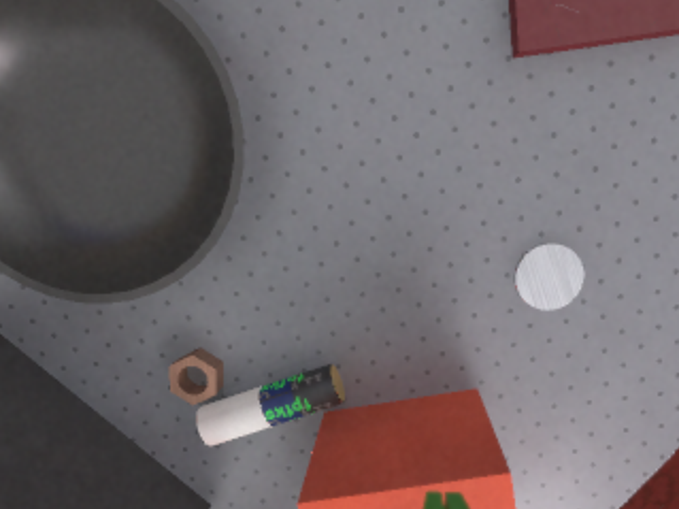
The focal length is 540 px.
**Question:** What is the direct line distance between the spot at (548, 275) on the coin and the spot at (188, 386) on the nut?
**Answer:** Around 13cm.

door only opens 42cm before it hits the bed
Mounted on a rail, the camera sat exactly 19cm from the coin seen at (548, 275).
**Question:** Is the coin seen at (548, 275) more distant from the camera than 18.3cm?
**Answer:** yes

